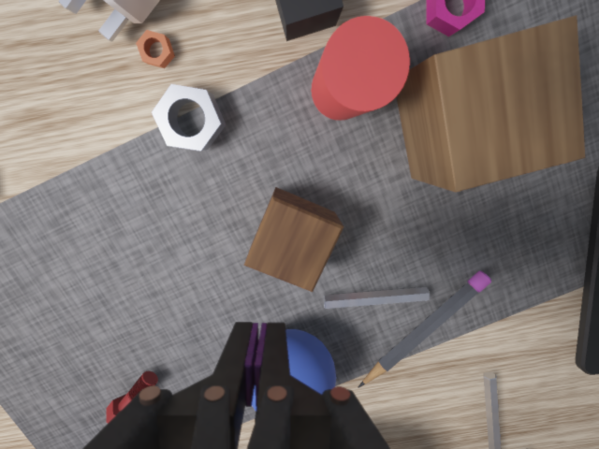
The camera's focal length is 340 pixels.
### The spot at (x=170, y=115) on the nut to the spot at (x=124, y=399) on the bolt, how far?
~19.1 centimeters

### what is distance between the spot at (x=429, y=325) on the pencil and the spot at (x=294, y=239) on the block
~11.9 centimeters

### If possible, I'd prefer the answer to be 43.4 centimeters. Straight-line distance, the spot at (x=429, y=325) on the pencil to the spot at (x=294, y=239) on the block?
~11.9 centimeters

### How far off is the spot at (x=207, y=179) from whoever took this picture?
~21.1 centimeters

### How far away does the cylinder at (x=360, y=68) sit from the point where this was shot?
~13.5 centimeters

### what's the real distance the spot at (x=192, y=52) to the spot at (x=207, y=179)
~7.2 centimeters

